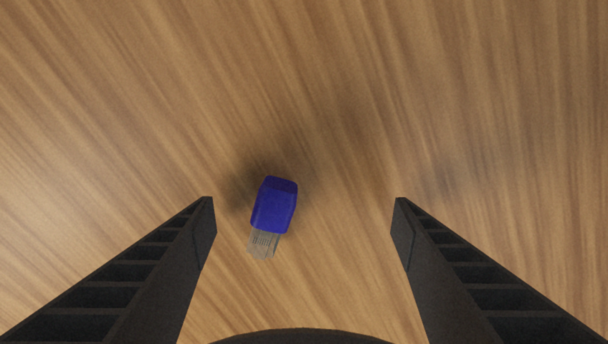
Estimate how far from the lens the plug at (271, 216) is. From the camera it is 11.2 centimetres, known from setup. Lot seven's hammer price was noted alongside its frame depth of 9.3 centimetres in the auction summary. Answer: 11.2 centimetres.
